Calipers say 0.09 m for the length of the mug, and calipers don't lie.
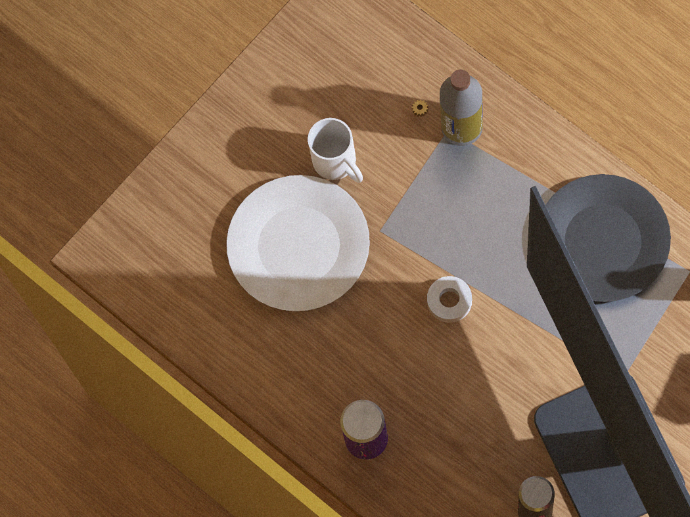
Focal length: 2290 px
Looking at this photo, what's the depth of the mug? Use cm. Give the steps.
Actual size ≈ 9.0 cm (as stated)
Edges: (324, 119), (339, 178)
Size in pixels = √((339 - 324)² + (178 - 119)²) = 61 px
Distance from the camera = focal length · actual size / size in pixels = 2290 · 9.0 / 61 = 337.9 cm
